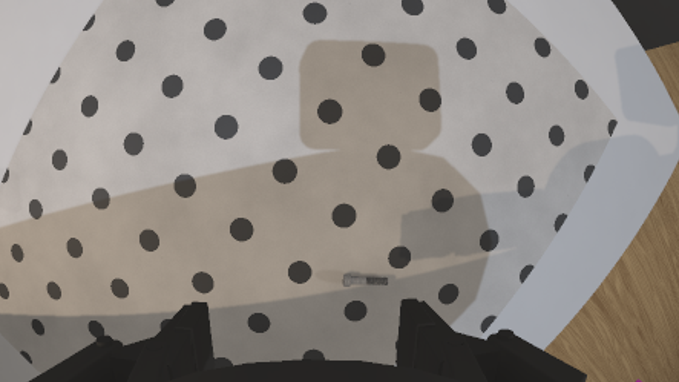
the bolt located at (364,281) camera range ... 215 mm
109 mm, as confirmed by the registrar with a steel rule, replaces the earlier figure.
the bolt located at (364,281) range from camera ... 109 mm
